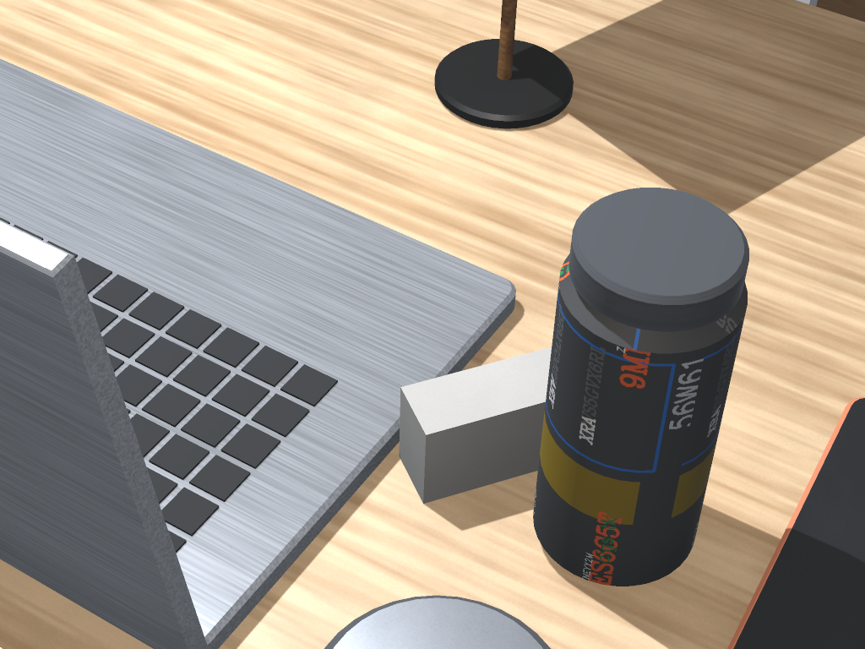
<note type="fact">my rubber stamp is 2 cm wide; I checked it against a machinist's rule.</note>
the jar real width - 6 cm
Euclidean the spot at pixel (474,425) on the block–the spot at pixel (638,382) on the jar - 10 cm
